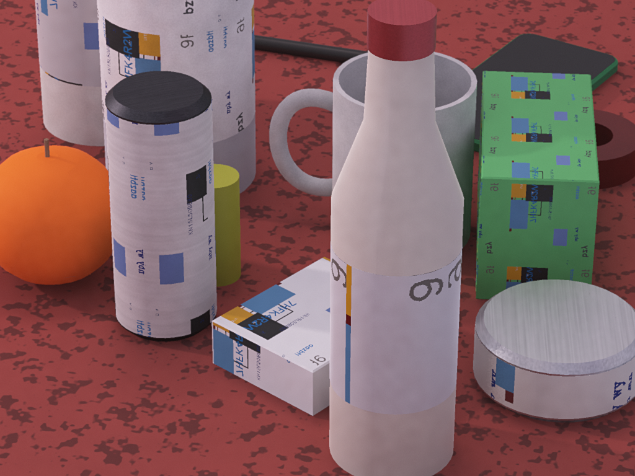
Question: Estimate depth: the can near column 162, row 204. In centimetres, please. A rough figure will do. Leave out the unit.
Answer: 111

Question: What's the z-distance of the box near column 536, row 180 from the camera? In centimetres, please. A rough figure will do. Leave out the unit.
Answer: 115

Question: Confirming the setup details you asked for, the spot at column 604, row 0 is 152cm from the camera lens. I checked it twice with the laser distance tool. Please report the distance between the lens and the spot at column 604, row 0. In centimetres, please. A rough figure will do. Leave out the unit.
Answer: 152

